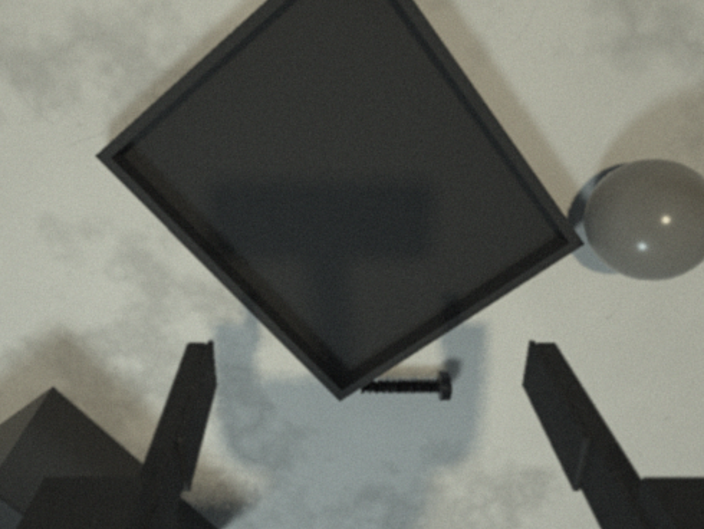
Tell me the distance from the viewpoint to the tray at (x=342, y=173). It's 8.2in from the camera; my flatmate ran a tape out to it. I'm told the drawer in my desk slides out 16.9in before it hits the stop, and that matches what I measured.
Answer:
8.2in
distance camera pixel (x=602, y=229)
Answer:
roughly 7.7in
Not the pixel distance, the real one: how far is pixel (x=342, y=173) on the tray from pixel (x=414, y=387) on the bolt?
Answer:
roughly 3.6in
